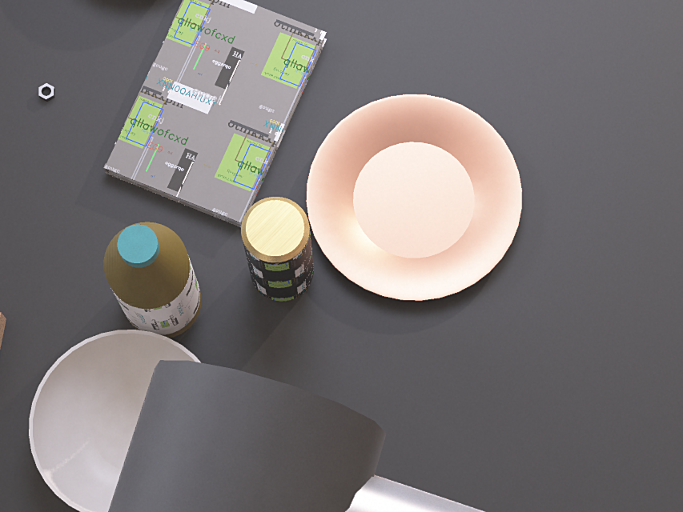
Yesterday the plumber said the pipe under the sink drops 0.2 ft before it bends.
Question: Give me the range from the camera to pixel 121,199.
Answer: 5.1 ft.

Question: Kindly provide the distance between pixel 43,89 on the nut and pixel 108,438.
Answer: 1 ft.

